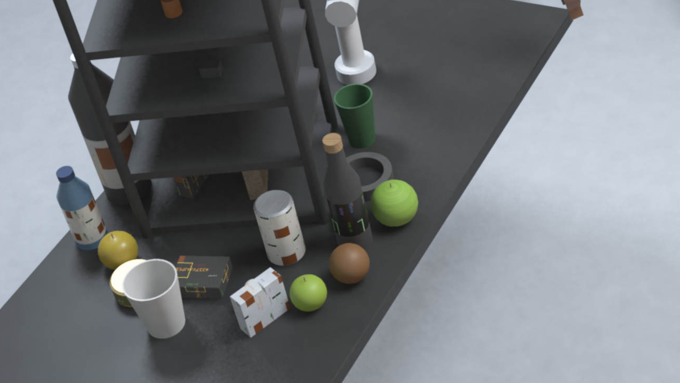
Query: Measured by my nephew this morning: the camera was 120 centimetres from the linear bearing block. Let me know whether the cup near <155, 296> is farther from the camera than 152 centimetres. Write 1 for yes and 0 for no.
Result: 1
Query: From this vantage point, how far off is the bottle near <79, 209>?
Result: Around 235 centimetres.
